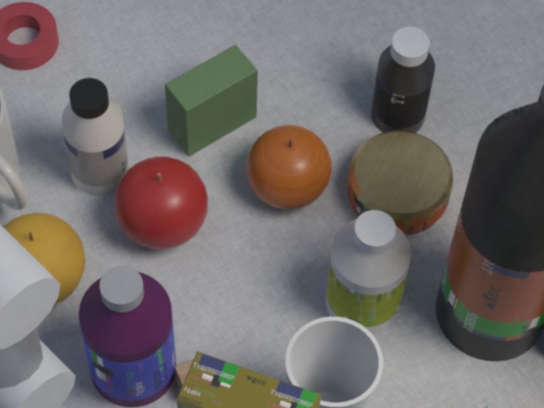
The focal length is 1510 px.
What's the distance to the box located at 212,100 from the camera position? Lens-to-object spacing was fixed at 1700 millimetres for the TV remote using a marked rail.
1220 millimetres.
